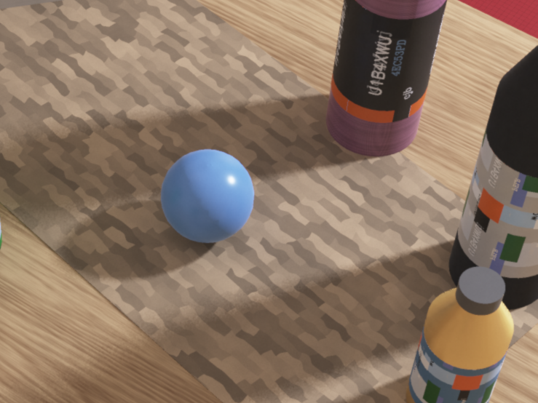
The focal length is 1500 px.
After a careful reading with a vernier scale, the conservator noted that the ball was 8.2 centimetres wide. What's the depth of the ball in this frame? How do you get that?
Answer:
Physical span = 8.2 cm (given)
Edge pixels: (161, 196), (253, 196)
Span in pixels = 253 − 161 = 92 px
Distance from the camera = focal length × physical span ÷ span in pixels = 1500 × 8.2 ÷ 92 = 133.7 cm
